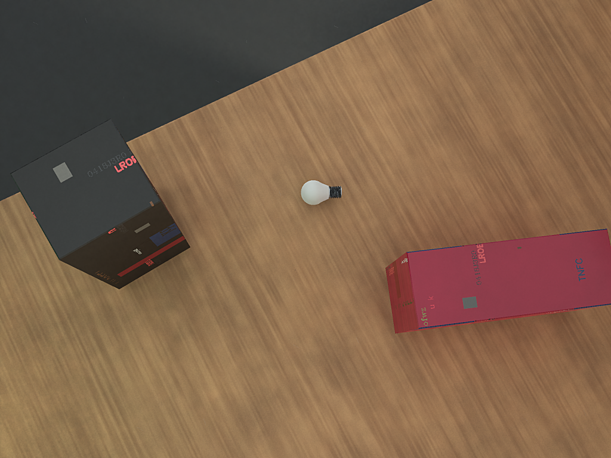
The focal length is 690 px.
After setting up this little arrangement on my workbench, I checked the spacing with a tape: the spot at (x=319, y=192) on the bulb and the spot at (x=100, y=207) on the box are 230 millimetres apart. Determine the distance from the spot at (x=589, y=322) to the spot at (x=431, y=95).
258 millimetres
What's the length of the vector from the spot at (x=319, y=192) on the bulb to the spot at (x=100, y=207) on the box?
It's 230 millimetres, as stated.
